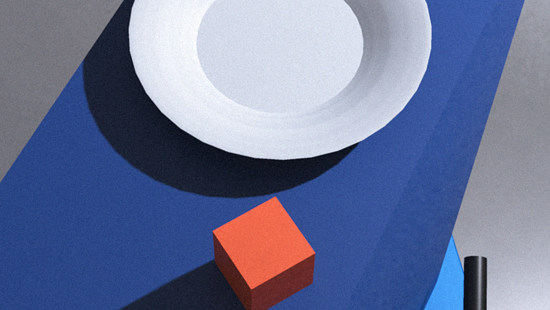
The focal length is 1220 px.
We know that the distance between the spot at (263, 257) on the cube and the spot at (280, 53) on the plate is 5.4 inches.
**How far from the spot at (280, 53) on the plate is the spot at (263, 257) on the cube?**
I get 5.4 inches.

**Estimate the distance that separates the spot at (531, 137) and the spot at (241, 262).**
Straight line: 77.3 inches.

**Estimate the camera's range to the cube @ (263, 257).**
It's 22.1 inches away.

